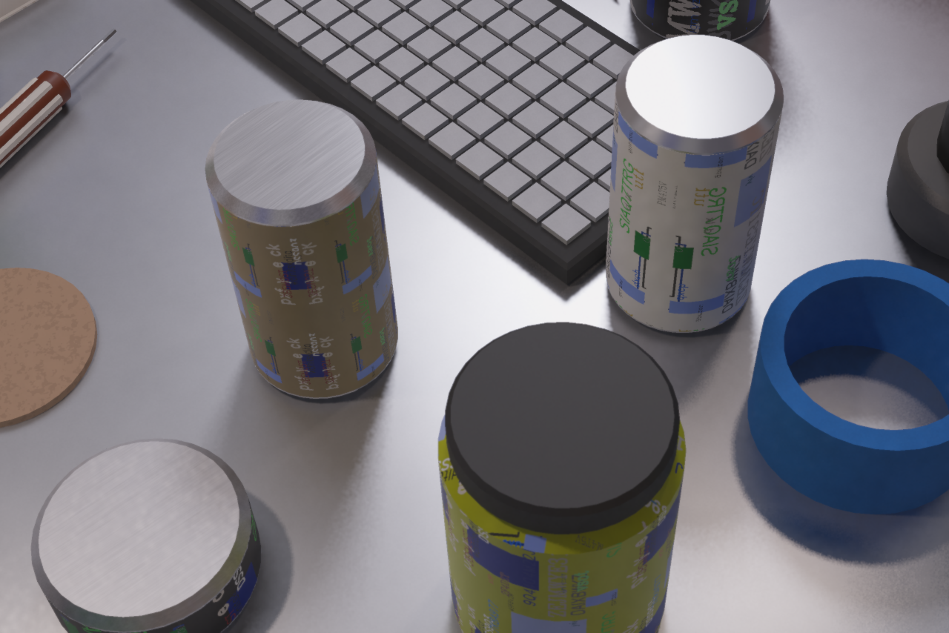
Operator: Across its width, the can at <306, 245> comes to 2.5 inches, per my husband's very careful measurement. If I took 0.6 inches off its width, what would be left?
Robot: 1.9 inches
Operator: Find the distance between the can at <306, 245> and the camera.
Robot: 22.4 inches
